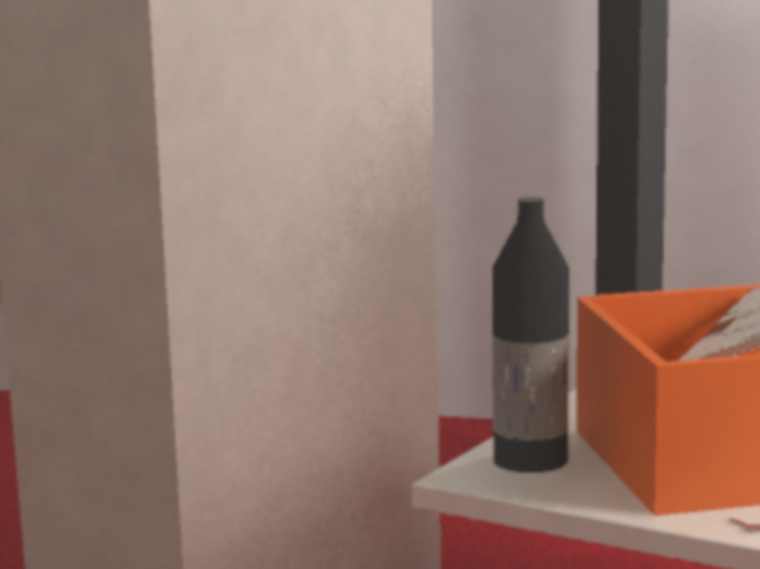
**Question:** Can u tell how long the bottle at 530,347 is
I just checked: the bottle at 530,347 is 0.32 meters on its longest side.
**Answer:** 0.32 meters

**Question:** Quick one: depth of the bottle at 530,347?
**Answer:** ~2.21 meters

